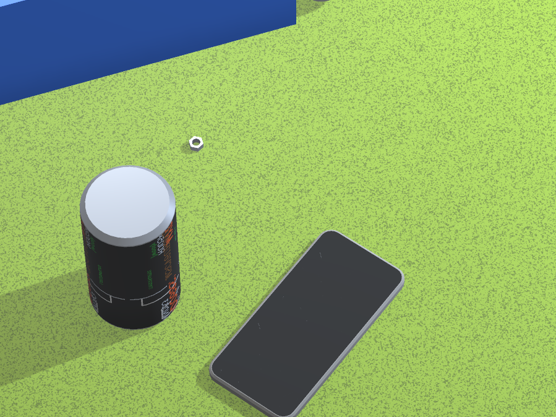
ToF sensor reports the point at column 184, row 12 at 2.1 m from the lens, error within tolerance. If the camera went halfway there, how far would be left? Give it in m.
That would be 1.05 m.
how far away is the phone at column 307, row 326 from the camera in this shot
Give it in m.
The depth is 2.01 m.
